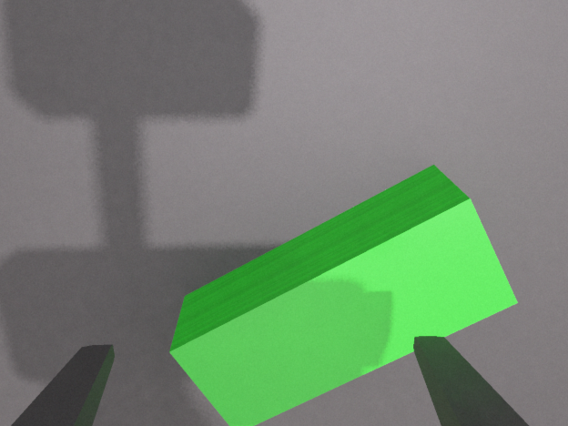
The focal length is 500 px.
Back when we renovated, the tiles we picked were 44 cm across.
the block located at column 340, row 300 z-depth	15.3 cm
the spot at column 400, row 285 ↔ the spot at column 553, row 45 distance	9 cm
